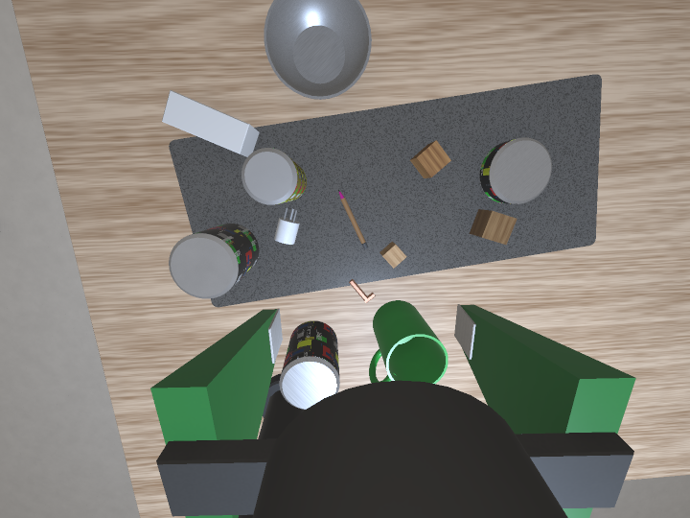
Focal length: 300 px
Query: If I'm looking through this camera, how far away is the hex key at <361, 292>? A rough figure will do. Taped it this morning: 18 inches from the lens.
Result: 18 inches
